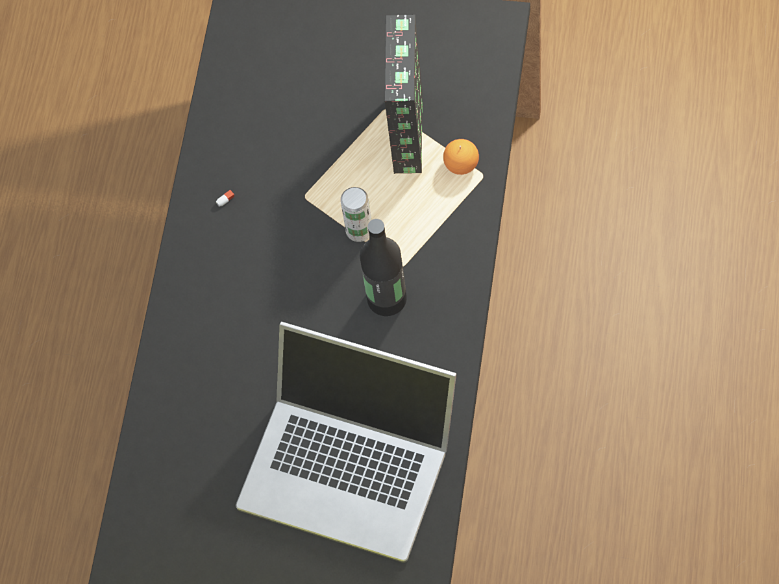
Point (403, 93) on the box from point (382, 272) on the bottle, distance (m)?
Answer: 0.34 meters or so.
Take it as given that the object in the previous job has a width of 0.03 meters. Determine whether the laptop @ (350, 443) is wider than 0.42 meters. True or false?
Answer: false
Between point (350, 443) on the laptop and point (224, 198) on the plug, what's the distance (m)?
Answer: Just about 0.57 meters.
